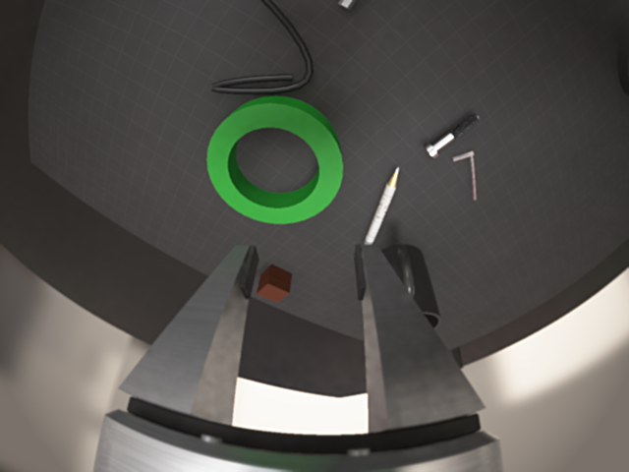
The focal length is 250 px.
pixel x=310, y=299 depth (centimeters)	37.2
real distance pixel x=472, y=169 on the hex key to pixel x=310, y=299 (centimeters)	28.2
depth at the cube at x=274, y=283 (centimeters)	29.9
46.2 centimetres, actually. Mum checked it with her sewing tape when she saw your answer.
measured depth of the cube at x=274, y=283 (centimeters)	46.2
